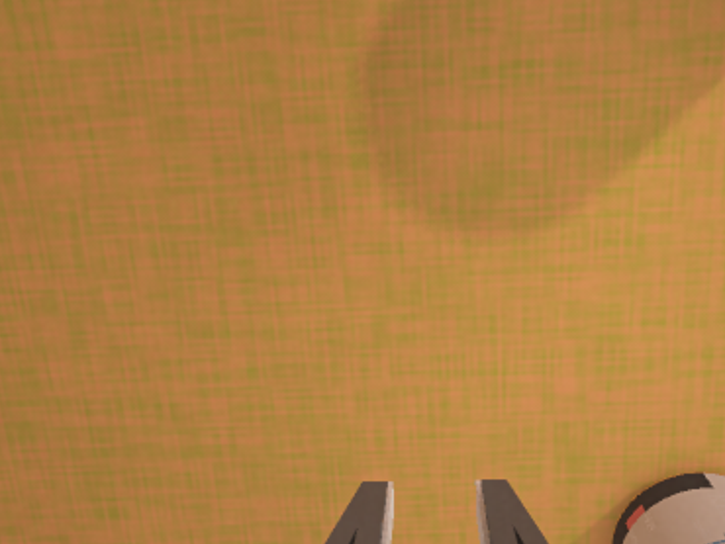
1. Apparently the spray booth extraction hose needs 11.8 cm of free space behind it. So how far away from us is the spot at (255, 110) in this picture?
28.4 cm
